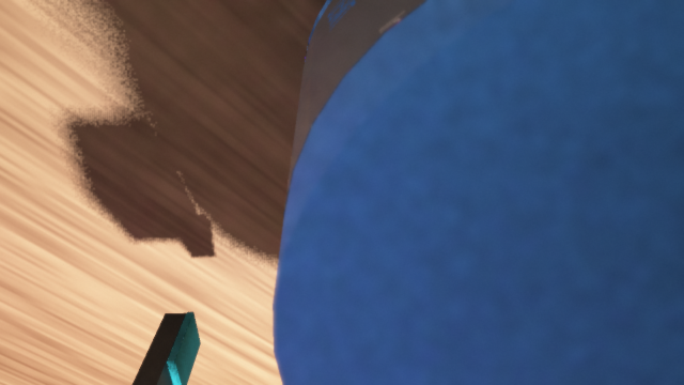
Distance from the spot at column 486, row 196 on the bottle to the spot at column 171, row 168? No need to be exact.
roughly 12 cm
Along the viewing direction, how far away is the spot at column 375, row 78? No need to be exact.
roughly 3 cm
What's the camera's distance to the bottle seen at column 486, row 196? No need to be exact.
roughly 2 cm
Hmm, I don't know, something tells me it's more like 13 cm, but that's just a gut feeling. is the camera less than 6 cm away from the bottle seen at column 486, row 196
yes
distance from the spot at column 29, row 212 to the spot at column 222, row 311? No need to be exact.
roughly 7 cm
